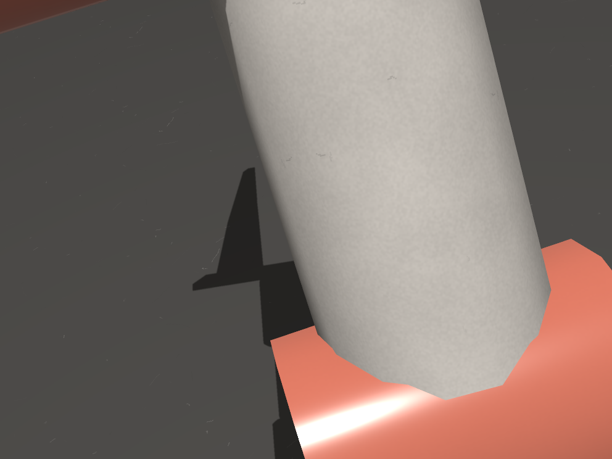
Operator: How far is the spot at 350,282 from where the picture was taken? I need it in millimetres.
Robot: approx. 172 millimetres
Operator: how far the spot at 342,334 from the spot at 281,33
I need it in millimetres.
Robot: approx. 63 millimetres
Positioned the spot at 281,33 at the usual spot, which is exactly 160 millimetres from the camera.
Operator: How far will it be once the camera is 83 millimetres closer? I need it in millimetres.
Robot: 77 millimetres
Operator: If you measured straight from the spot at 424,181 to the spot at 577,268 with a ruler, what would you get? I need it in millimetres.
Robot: approx. 49 millimetres
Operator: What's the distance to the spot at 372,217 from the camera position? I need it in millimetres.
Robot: approx. 166 millimetres
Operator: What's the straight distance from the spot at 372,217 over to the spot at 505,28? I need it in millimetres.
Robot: approx. 583 millimetres
